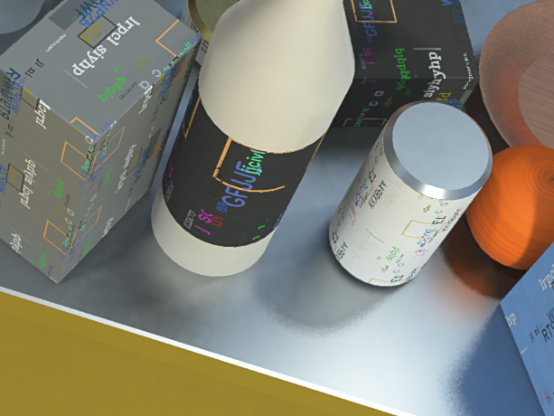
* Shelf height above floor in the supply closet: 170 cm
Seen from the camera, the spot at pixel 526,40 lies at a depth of 102 cm.
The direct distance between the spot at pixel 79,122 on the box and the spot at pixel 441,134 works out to 22 cm.
